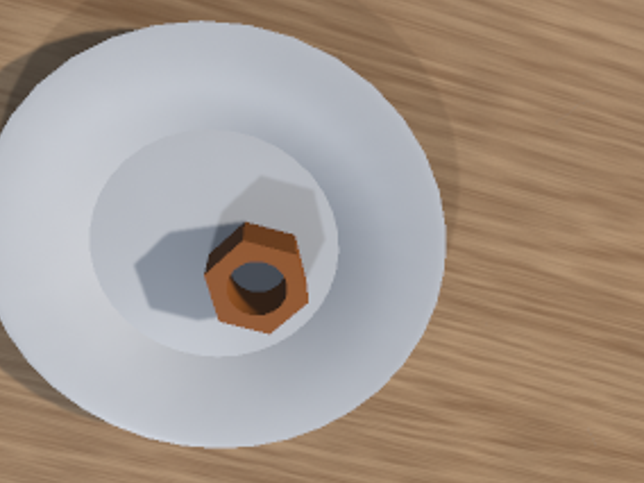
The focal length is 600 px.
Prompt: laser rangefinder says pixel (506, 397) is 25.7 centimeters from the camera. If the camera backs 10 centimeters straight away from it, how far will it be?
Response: 35.7 centimeters.

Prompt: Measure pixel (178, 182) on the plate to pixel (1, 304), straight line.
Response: Approximately 7.8 centimeters.

